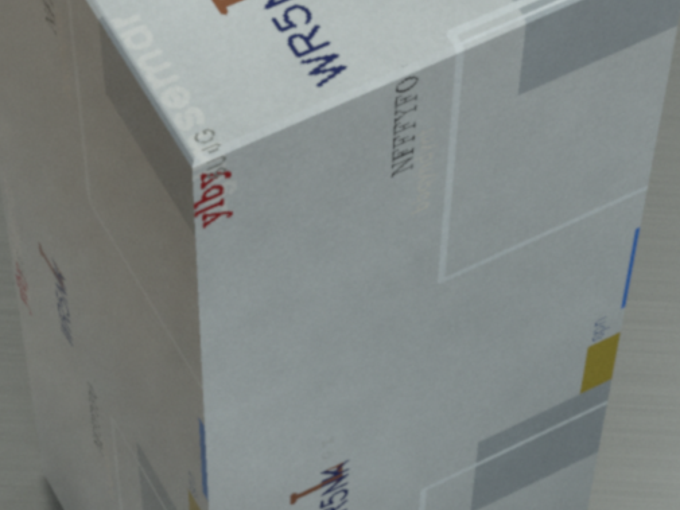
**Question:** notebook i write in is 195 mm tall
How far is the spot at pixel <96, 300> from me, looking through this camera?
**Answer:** around 418 mm

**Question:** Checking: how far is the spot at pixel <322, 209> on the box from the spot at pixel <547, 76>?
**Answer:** around 33 mm

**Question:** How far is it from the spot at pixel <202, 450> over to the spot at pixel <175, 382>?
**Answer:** around 10 mm

